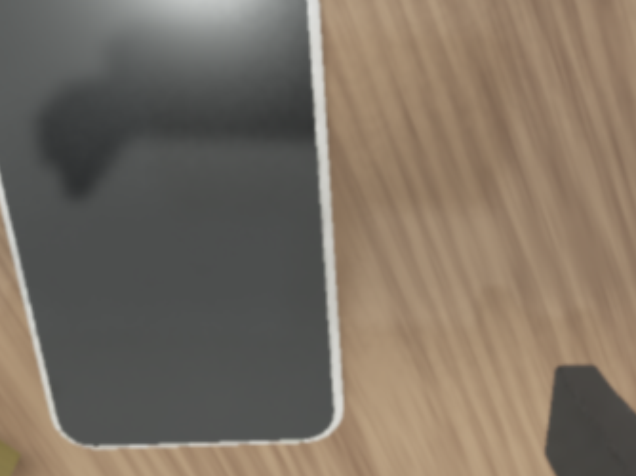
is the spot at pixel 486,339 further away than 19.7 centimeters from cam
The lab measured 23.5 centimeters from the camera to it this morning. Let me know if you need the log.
Yes
